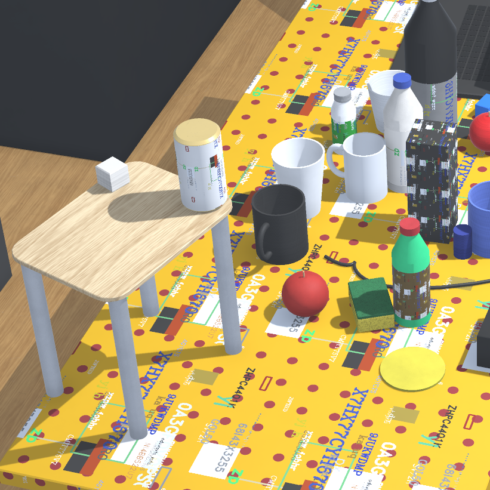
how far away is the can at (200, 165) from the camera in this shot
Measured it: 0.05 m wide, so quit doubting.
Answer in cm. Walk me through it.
True size = 5.0 cm (as stated)
Opposite edges: (177, 168), (223, 162)
Size in pixels = √((223 - 177)² + (168 - 162)²) = 46 px
Focal length ≈ 1800 px
Depth = focal length × true size / size in pixels = 1800 × 5.0 / 46 = 195.7 cm
